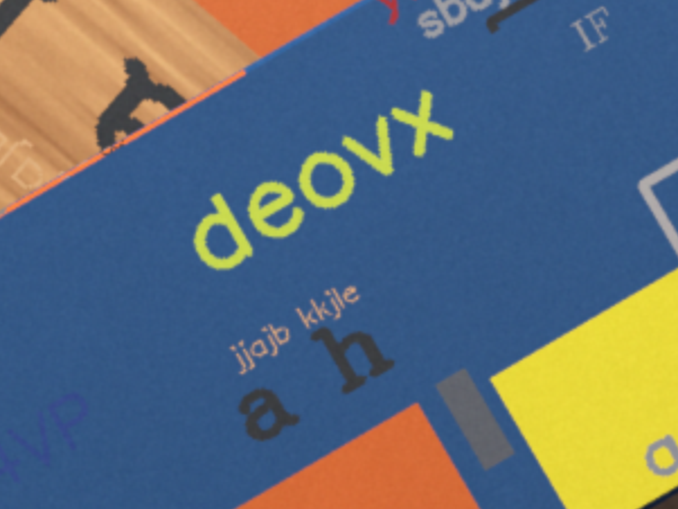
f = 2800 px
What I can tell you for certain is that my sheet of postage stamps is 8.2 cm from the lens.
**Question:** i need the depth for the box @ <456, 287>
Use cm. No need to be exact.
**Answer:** The distance between the lens and the box @ <456, 287> is 32 cm.

